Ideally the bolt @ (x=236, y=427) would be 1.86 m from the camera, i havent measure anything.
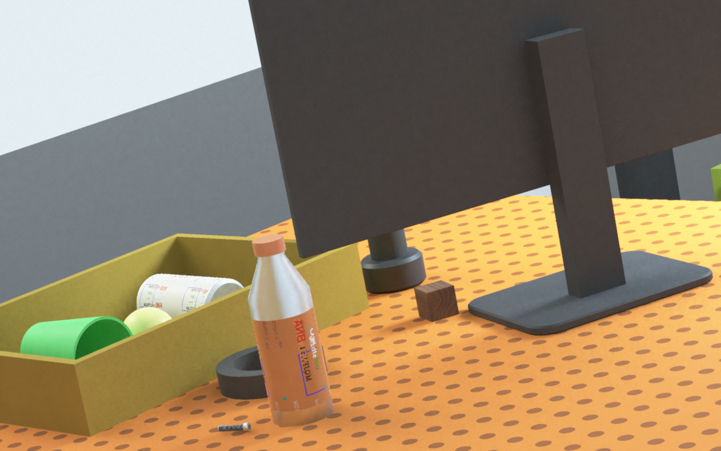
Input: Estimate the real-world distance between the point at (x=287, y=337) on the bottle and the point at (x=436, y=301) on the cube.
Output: ~0.31 m
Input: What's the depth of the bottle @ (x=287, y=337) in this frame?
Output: ~2.09 m
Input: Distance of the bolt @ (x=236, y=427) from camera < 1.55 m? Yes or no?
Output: No
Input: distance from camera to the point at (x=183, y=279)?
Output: ~2.46 m
